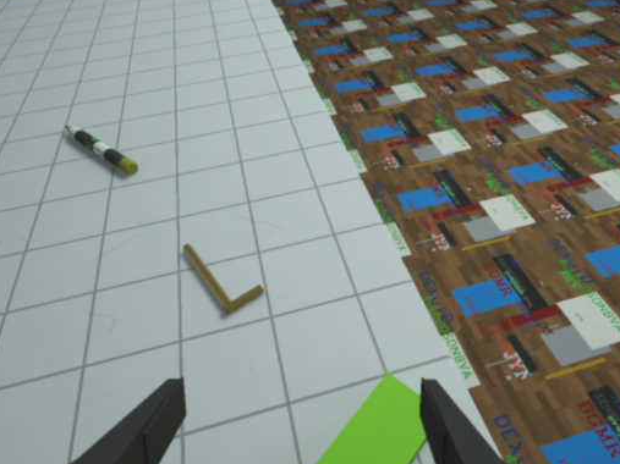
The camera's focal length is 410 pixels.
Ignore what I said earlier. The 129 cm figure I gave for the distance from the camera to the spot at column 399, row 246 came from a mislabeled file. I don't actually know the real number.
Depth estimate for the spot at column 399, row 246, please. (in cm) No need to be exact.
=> 107 cm
